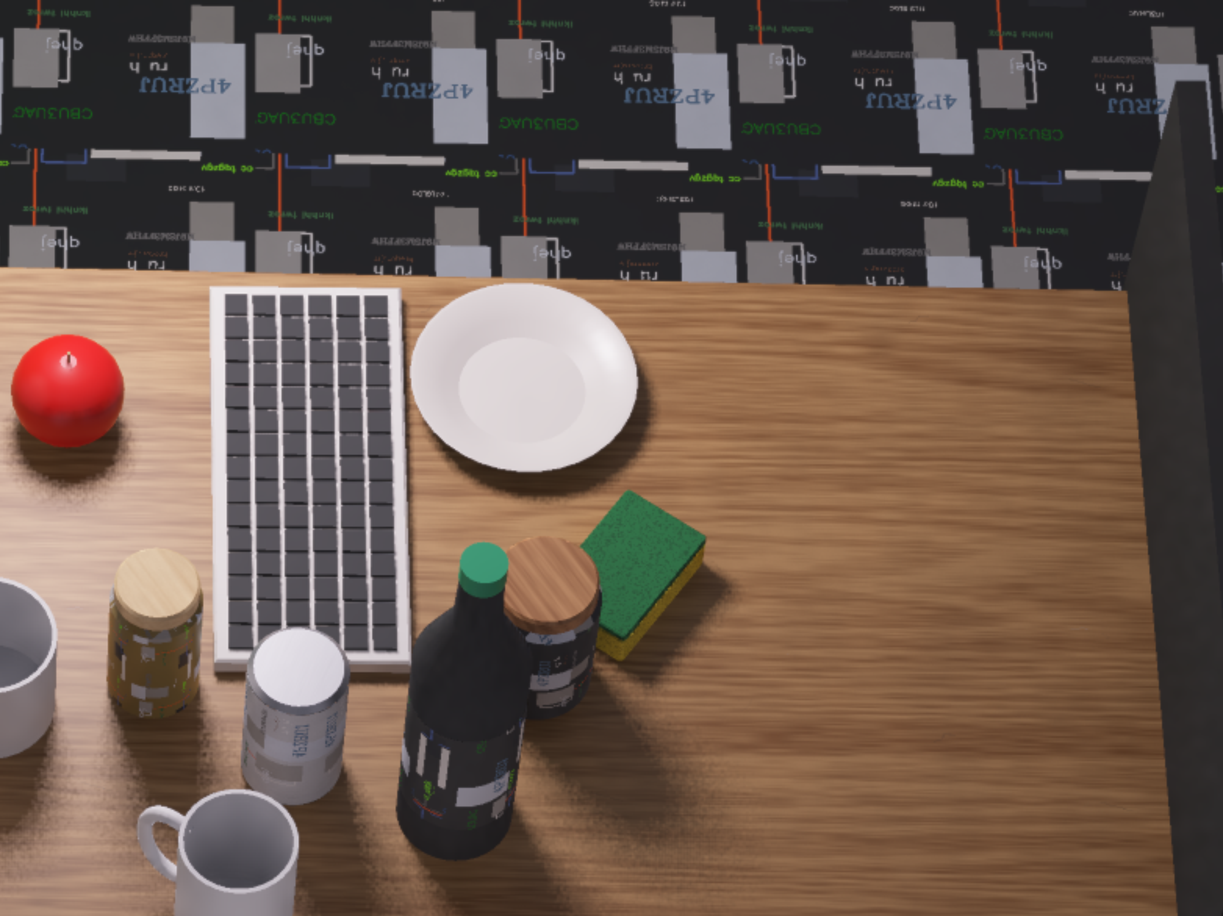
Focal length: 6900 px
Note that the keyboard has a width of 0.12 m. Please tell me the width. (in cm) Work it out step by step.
Actual size = 12.0 cm (as stated)
So the width is 12.0 cm.
